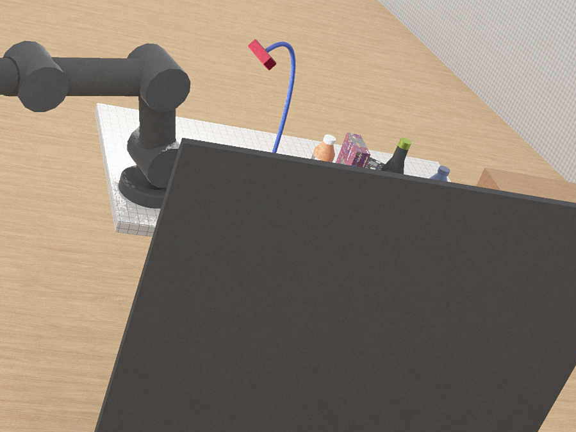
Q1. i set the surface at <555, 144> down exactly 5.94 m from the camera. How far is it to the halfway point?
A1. 2.97 m

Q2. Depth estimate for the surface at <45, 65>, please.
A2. 2.2 m

